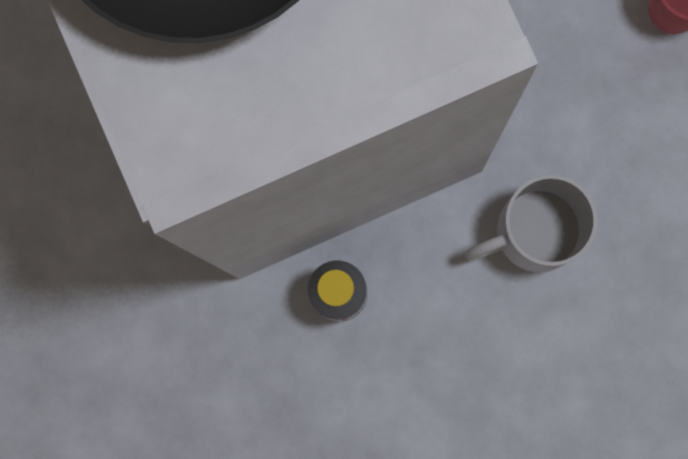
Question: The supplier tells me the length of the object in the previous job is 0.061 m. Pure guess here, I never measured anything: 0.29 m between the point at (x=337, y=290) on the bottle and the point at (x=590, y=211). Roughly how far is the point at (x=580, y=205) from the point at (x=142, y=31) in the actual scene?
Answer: About 0.58 m.

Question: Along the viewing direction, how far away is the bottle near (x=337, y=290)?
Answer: Maybe 1.219 m.

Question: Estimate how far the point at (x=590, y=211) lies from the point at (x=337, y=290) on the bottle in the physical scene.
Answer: 0.227 m or so.

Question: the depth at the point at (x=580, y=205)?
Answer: Around 1.28 m.

